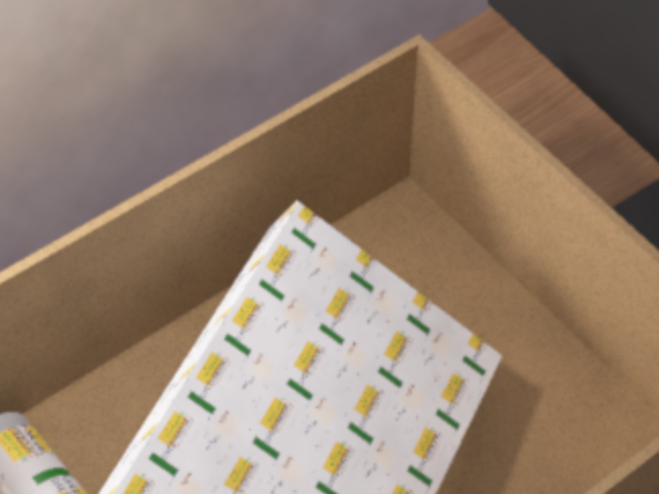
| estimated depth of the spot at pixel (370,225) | 1377 millimetres |
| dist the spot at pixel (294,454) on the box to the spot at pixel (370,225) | 322 millimetres |
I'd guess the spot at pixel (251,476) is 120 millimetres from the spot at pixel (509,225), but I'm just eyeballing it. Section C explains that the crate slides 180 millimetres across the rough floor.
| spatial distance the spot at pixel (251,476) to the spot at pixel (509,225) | 348 millimetres |
